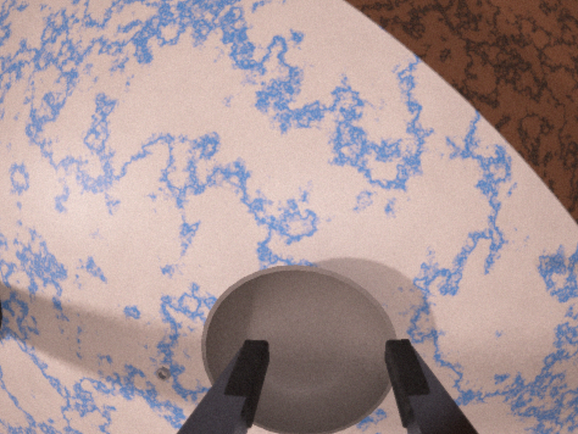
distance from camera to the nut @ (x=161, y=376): 243 mm
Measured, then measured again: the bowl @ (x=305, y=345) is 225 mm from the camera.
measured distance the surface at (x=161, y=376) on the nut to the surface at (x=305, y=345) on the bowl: 117 mm
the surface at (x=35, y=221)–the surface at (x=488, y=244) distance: 346 mm
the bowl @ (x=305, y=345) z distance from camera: 225 mm
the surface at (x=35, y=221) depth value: 248 mm
